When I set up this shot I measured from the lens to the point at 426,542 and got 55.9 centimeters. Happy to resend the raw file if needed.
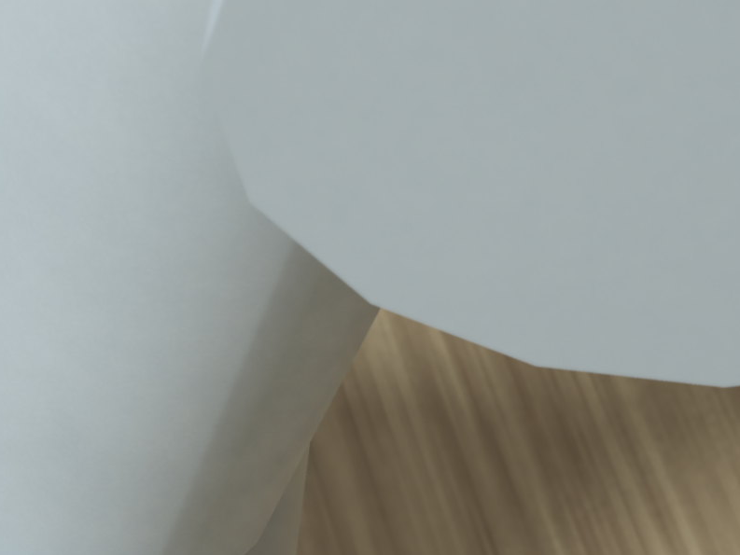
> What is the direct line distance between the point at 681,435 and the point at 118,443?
32.2 centimeters
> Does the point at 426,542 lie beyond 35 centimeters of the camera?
yes
